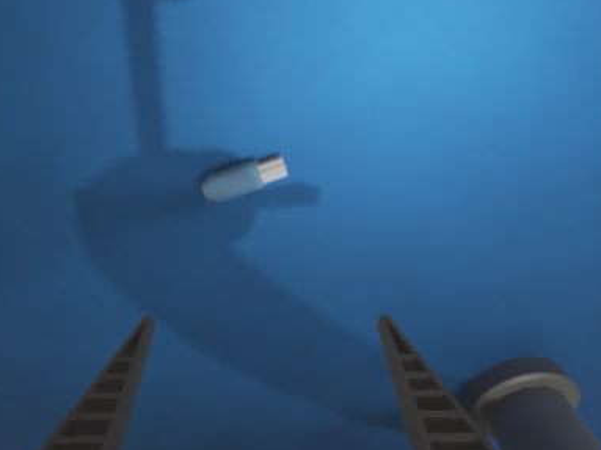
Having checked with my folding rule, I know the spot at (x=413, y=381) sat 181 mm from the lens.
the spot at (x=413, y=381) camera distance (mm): 181
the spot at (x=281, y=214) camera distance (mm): 378
